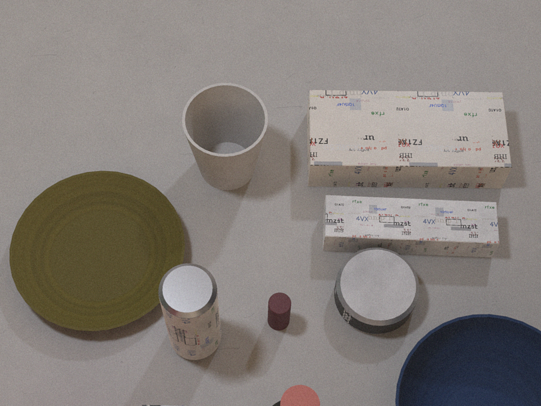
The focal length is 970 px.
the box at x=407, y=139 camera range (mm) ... 1040
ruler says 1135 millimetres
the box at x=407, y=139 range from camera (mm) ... 1135
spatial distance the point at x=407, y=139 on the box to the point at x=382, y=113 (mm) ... 45
